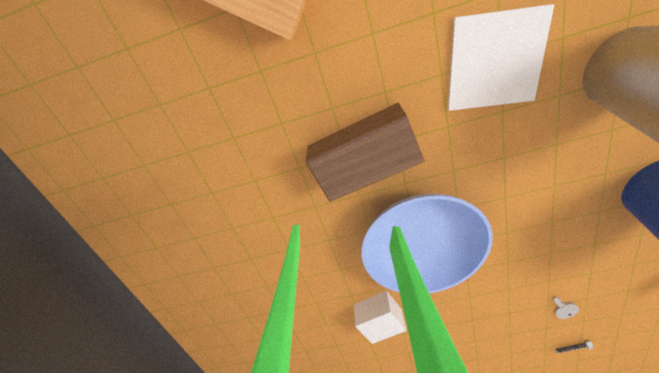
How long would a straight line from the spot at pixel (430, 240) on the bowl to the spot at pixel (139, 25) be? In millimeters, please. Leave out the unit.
294
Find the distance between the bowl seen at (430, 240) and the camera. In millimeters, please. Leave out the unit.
312
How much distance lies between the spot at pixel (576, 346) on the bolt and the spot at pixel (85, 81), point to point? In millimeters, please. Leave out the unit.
580
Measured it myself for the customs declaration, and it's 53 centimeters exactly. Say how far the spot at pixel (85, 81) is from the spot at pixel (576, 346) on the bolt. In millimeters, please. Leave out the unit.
530
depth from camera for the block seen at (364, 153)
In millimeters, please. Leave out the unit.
212
